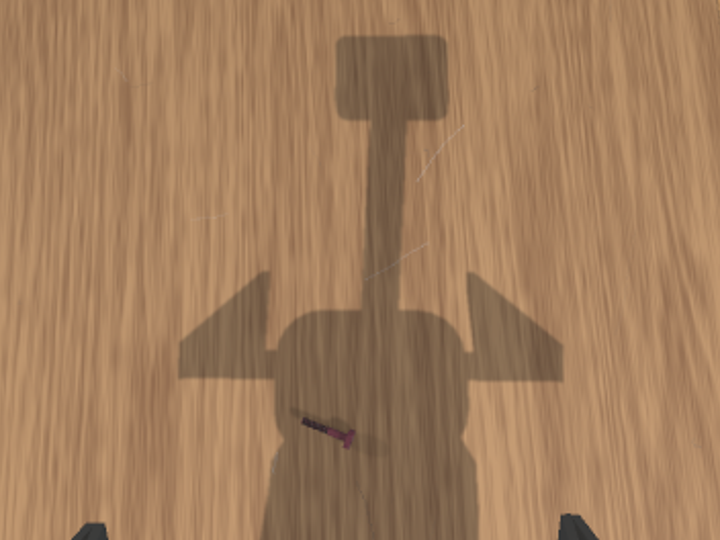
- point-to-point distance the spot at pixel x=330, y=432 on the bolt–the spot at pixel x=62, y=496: 13.8cm
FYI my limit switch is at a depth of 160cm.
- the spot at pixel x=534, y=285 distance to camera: 40.7cm
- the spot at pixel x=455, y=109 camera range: 42.6cm
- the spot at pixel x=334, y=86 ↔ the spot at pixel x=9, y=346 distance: 21.8cm
